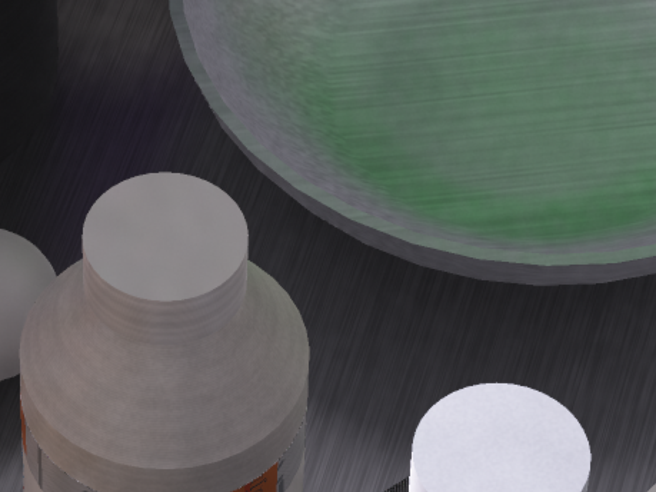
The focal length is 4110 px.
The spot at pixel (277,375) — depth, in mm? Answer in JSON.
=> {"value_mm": 758}
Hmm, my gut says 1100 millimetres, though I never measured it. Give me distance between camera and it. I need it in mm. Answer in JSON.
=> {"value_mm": 758}
